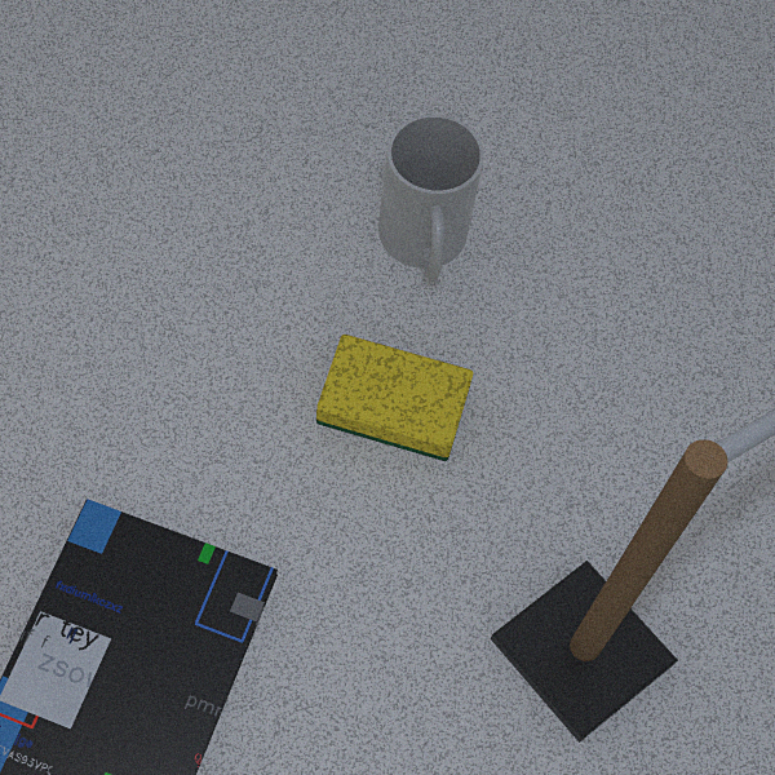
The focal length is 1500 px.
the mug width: 6.9 cm
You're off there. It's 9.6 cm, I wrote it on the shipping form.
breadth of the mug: 9.6 cm
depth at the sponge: 156.7 cm
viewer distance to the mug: 158.2 cm
